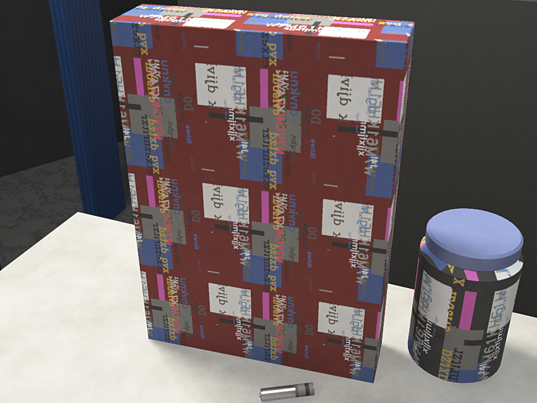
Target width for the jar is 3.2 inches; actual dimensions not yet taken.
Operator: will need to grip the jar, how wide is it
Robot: 3 inches
